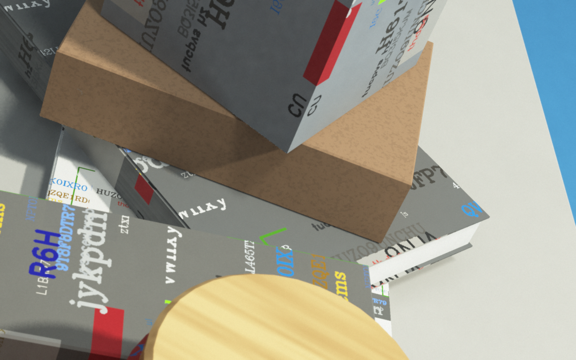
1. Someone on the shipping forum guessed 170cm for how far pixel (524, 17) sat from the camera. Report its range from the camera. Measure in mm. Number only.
2117
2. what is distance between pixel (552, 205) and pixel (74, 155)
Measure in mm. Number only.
263
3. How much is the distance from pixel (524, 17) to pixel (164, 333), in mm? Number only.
1860
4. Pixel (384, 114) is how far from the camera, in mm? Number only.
566
